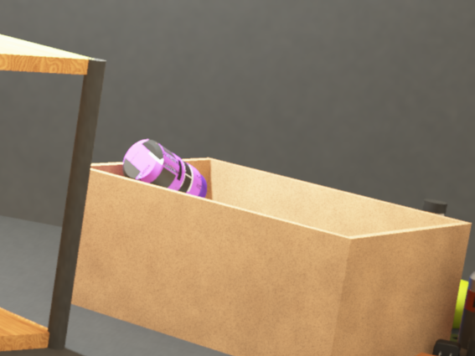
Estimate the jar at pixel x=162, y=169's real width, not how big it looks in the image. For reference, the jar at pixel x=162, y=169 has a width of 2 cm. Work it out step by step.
True span ~ 2.0 cm (given)
There's nothing to calculate: the width is 2.0 cm.
